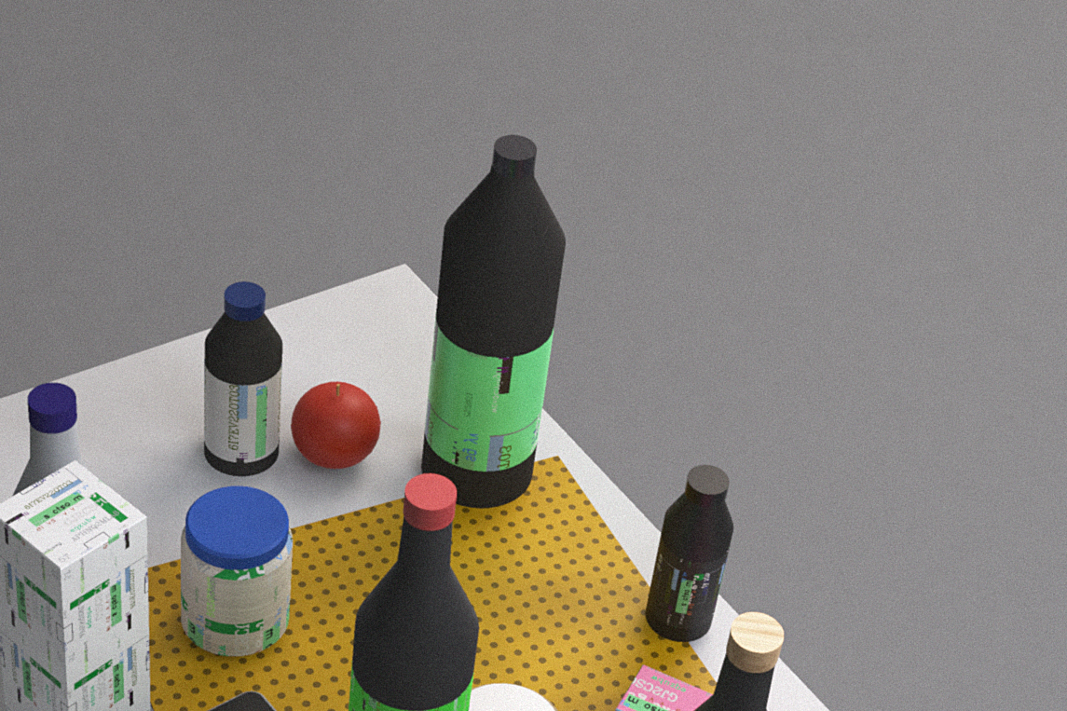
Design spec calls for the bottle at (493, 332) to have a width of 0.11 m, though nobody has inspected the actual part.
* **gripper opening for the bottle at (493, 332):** 0.09 m.
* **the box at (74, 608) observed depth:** 1.33 m.
